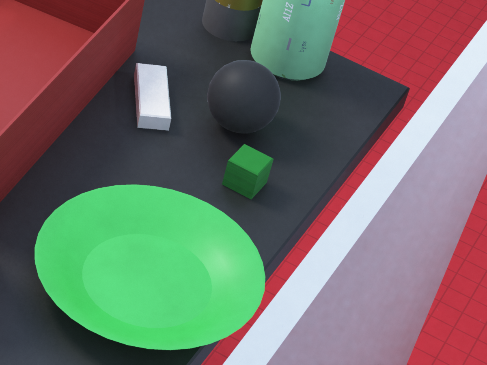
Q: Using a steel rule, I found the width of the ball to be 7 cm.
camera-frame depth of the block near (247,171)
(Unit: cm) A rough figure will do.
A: about 128 cm
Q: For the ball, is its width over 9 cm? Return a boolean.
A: false
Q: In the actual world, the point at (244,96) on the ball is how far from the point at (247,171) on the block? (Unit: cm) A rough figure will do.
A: about 8 cm
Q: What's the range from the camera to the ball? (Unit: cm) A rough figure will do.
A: about 132 cm
